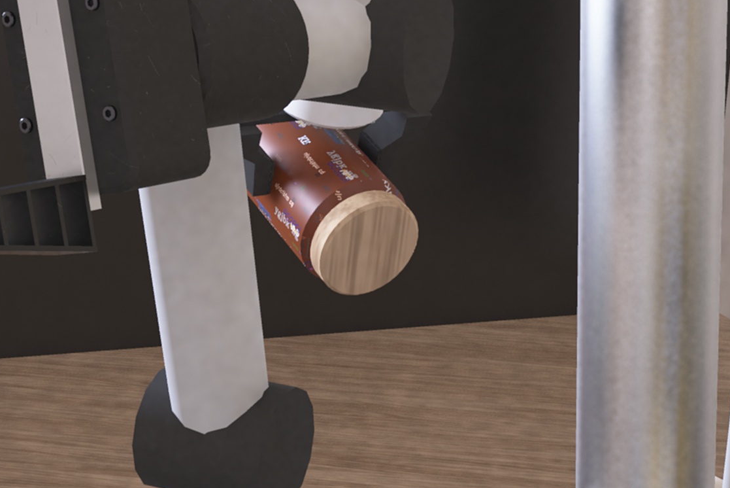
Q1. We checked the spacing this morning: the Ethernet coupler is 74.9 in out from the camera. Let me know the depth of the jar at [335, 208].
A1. 35 in

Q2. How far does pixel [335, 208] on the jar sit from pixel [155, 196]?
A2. 10.3 in

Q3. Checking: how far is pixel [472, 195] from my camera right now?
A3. 169.1 in

